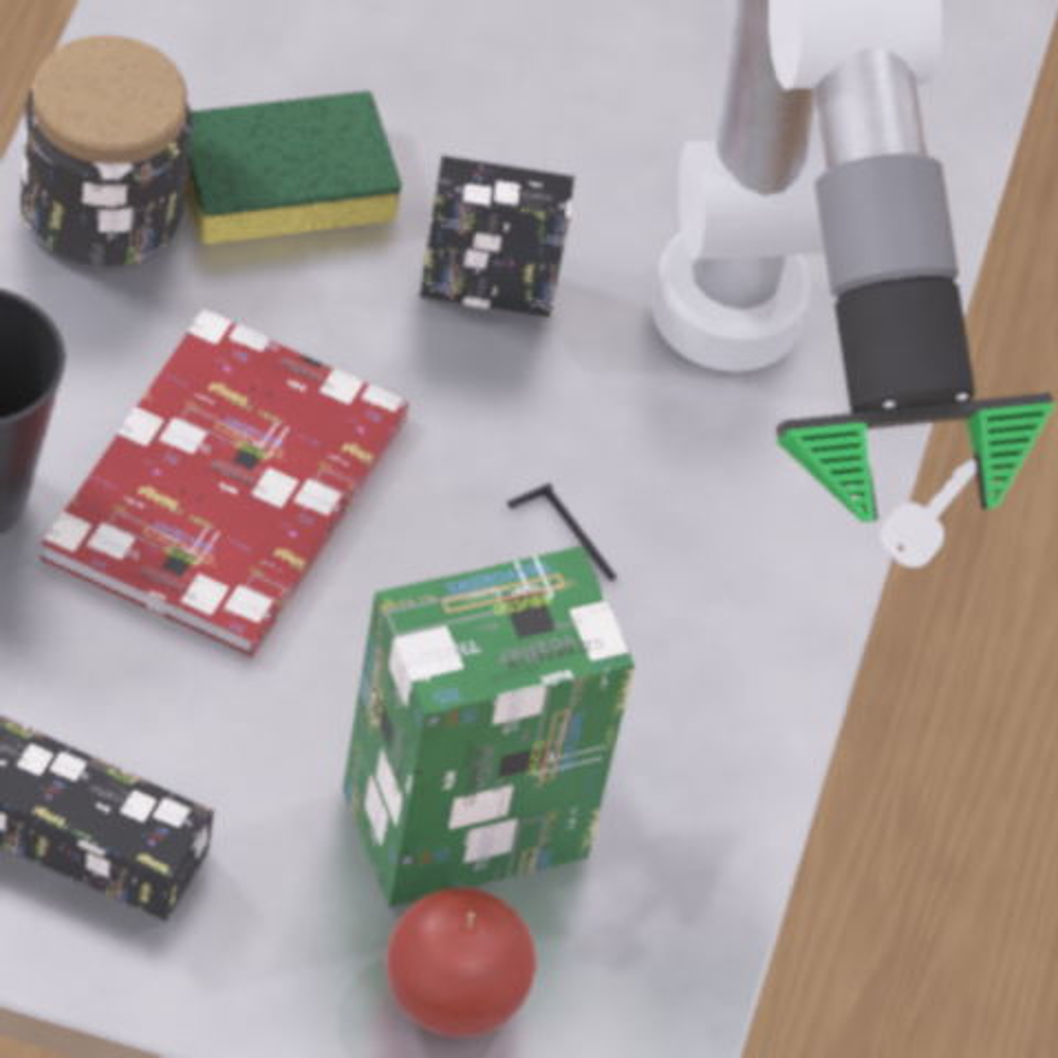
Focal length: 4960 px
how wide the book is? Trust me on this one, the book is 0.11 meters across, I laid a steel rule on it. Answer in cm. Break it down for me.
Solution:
True span ≈ 11.0 cm, as given
There's nothing to calculate: the width is 11.0 cm.
